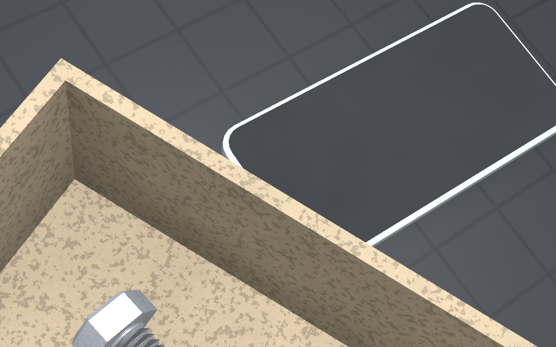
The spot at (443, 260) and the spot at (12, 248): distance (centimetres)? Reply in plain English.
Just about 16 cm.

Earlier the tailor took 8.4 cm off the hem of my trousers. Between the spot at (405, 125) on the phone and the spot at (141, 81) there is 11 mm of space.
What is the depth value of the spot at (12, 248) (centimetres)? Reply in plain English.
Maybe 32.1 cm.

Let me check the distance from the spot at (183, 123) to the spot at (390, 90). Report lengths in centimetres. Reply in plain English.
Straight line: 8.5 cm.

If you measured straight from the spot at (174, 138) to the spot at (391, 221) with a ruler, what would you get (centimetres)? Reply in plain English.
It's about 10.9 cm.

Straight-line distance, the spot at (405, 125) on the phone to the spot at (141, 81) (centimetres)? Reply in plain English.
I think there's been a mix-up: it looks like 10.6 cm, not 11 mm.

